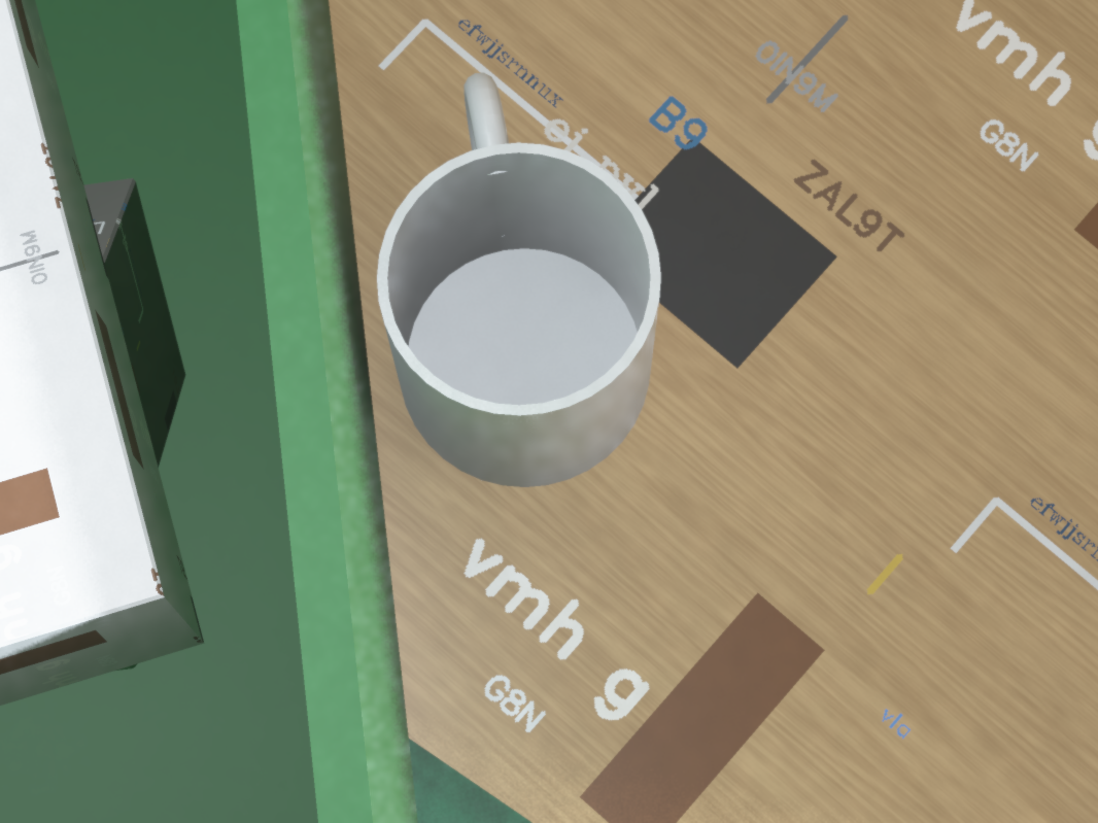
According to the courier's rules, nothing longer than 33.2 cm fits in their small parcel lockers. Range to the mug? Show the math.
Physical span ≈ 8.7 cm
Endpoints: (389, 226), (650, 367)
Span in pixels = √((650 − 389)² + (367 − 226)²) = 297 px
Focal length ≈ 2650 px
Depth = focal length × physical span ÷ span in pixels = 2650 × 8.7 ÷ 297 = 77.6 cm
